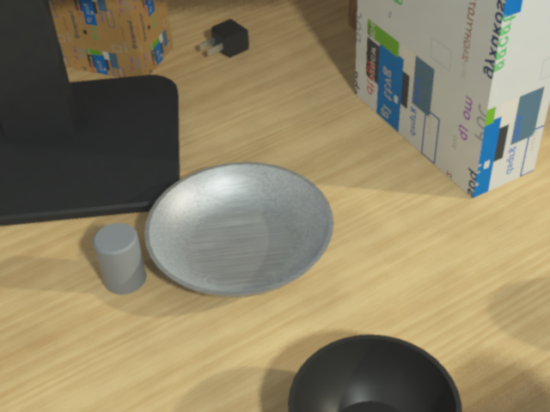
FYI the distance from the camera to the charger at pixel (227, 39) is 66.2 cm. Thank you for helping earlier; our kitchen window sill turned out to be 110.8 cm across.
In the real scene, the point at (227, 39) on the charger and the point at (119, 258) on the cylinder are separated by 25.8 cm, point to point.
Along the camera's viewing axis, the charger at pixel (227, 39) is 66.2 cm out.
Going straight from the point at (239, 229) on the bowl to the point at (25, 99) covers 18.1 cm.
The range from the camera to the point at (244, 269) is 49.9 cm.
